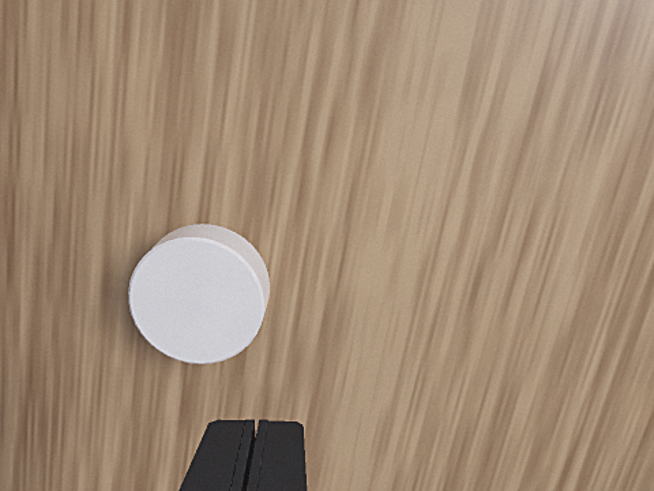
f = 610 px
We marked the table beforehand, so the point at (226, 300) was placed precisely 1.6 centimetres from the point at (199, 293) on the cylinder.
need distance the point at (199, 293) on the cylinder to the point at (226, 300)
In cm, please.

1.6 centimetres.

